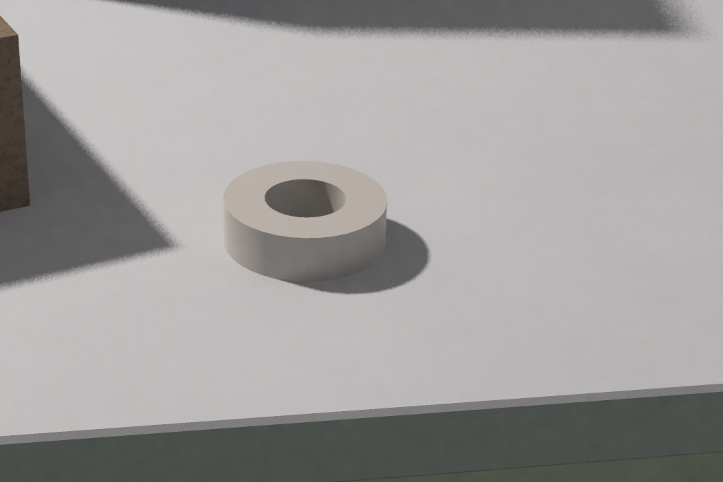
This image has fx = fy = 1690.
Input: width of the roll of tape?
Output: Around 2.5 inches.
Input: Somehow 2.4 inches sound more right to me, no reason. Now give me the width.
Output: Around 2.5 inches.
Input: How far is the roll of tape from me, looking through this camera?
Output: Around 24.9 inches.
